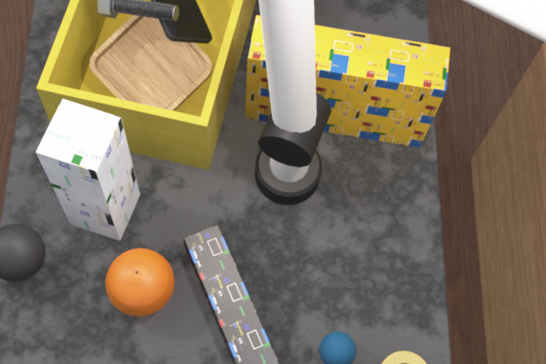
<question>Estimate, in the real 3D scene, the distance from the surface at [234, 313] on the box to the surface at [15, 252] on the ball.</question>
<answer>around 255 millimetres</answer>
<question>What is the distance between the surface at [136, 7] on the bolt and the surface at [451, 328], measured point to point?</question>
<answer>around 983 millimetres</answer>
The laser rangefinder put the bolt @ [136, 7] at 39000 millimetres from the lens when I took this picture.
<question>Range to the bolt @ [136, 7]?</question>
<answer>That 39000 millimetres doesn't fit this picture. I'd estimate 1023 millimetres.</answer>
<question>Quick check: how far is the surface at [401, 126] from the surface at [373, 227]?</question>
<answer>around 131 millimetres</answer>
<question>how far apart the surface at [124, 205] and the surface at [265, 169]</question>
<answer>around 176 millimetres</answer>
